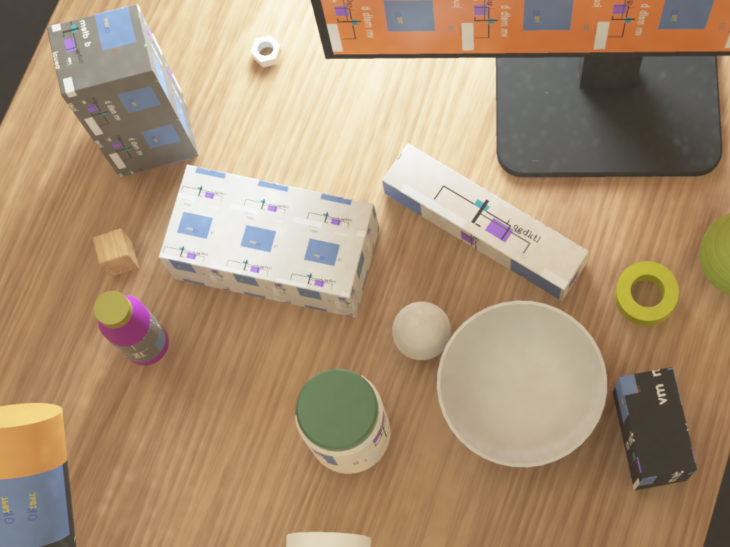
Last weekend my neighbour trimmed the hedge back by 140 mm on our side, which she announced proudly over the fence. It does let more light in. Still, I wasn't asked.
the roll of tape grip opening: 57 mm
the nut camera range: 1374 mm
